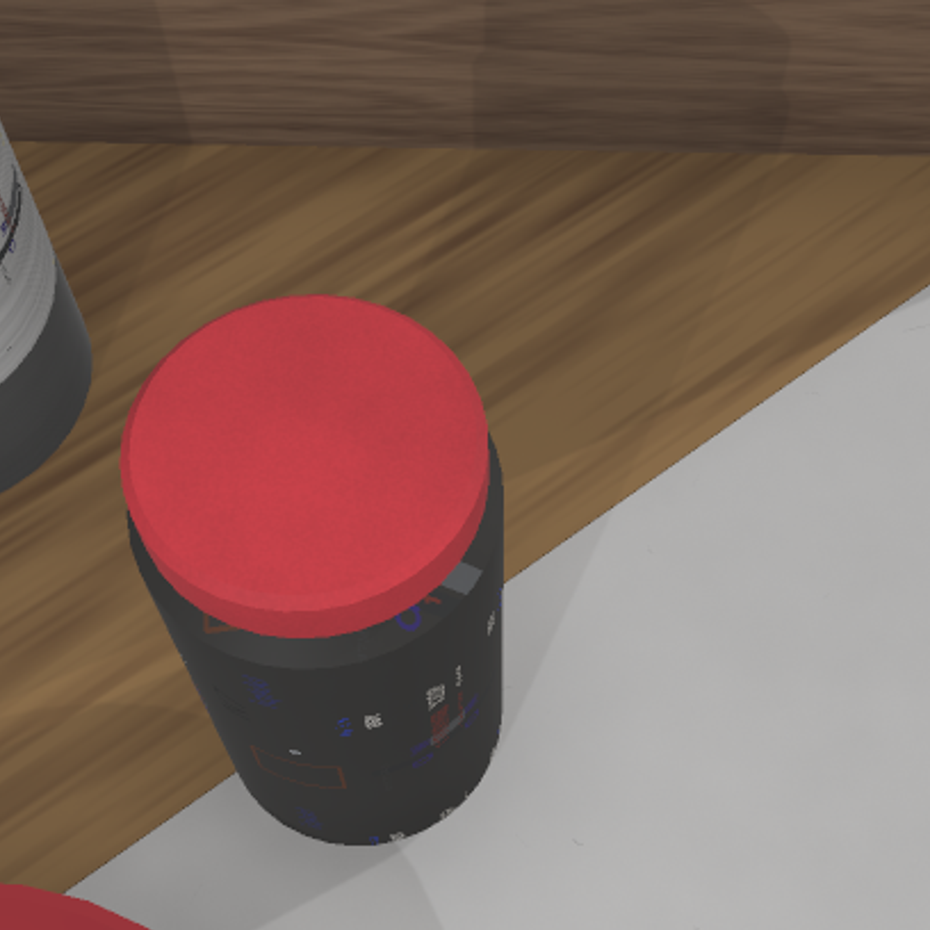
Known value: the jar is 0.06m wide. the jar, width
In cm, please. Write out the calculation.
True span = 6.0 cm (from the question)
No estimate is needed, so the answer is 6.0 cm.
